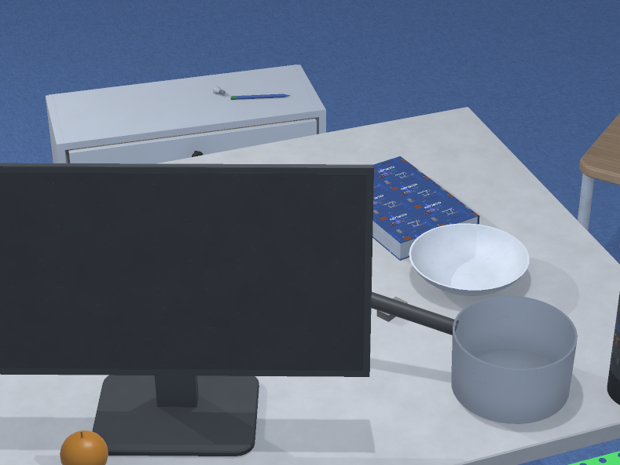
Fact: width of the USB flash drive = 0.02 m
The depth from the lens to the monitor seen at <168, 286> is 1.87 m.
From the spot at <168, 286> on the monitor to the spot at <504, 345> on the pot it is 0.53 m.
